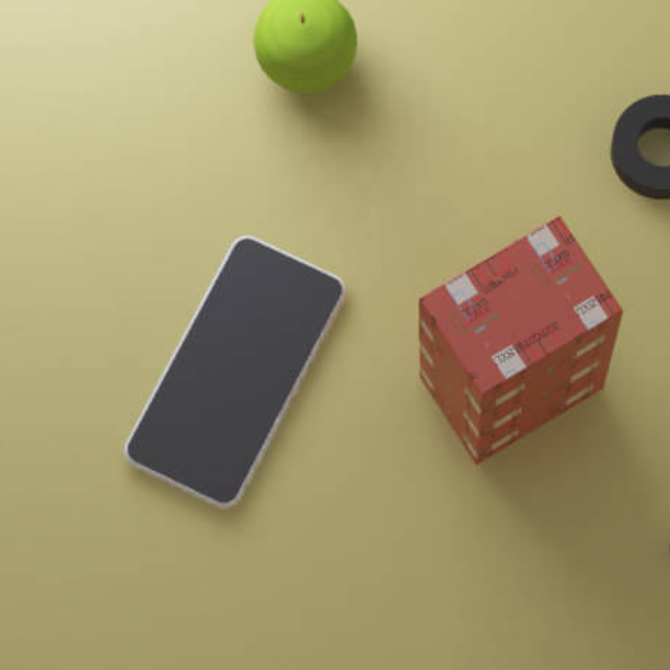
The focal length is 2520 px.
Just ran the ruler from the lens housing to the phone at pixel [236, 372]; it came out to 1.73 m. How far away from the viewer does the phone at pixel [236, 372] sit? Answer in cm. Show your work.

Depth = 173.0 cm (given)
There's nothing to calculate: the depth is 173.0 cm.
